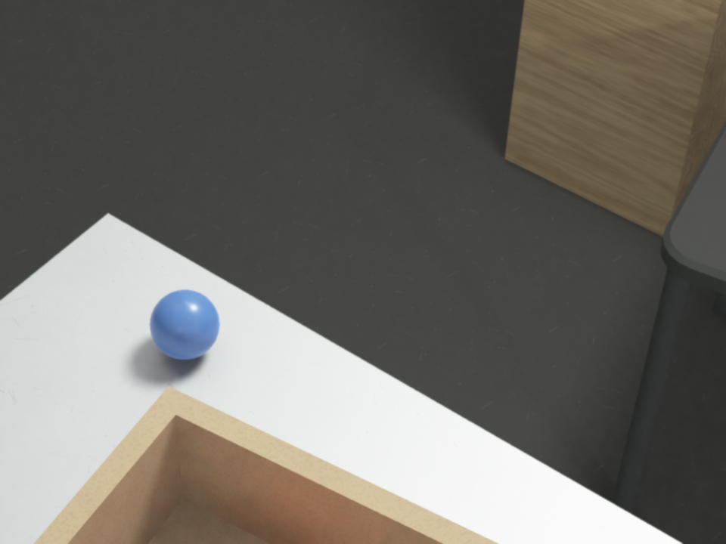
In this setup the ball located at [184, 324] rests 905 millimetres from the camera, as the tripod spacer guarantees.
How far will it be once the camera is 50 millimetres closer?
It works out to 855 millimetres.
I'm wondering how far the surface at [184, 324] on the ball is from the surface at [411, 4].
1832 millimetres
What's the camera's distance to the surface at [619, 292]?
That's 2232 millimetres.
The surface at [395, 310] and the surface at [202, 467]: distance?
Straight line: 1374 millimetres.
